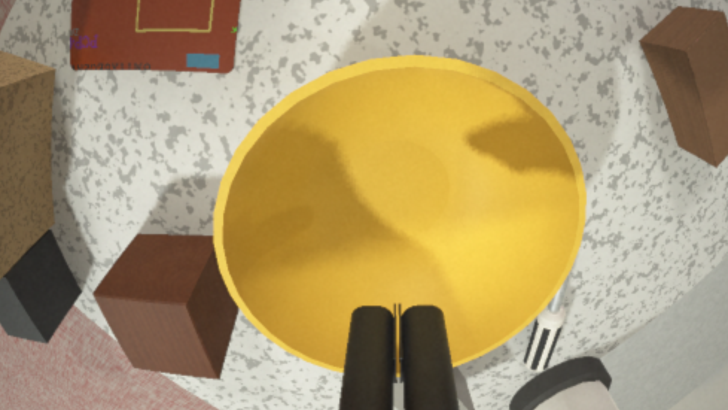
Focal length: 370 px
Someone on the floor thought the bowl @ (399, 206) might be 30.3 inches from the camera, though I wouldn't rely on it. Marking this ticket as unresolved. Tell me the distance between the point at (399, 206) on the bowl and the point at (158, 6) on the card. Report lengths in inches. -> 5.3 inches.
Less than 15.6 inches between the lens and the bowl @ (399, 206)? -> Yes.
